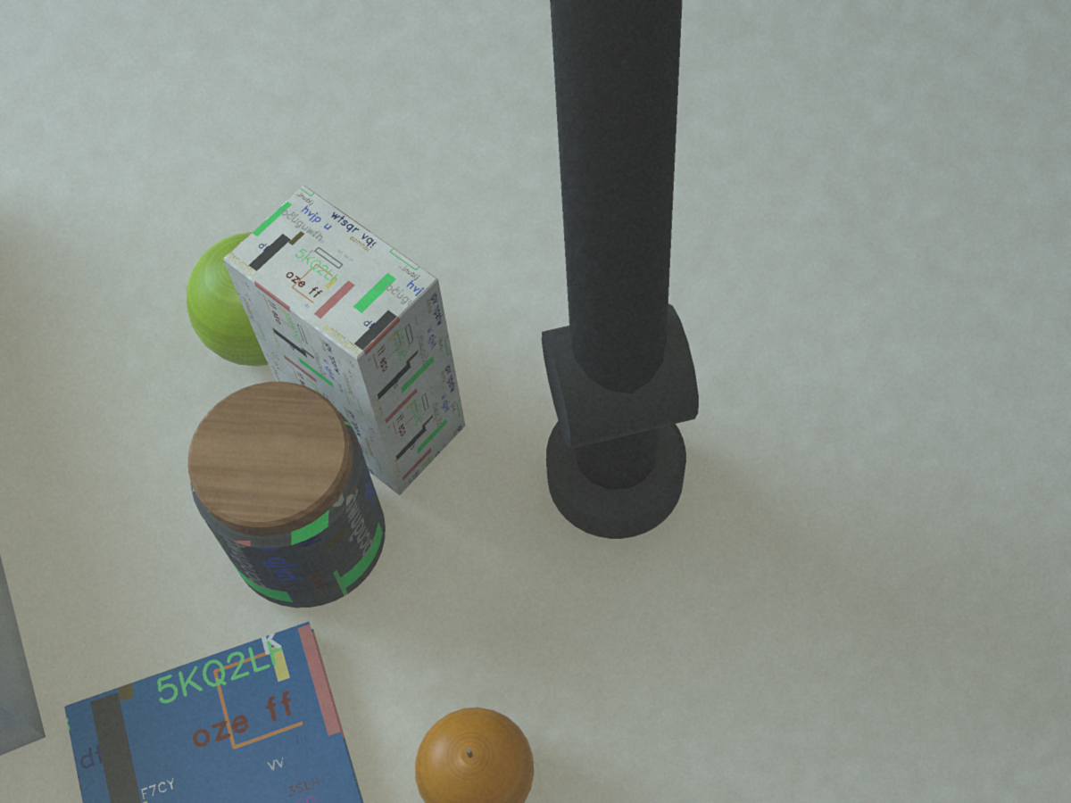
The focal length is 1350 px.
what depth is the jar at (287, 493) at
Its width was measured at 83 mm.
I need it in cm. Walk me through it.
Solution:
Physical span ~ 8.3 cm, as given
Edges: (212, 532), (363, 457)
Span in pixels = sqrt((363 - 212)**2 + (532 - 457)**2) = 169 px
Depth = focal length * physical span / span in pixels = 1350 * 8.3 / 169 = 66.3 cm
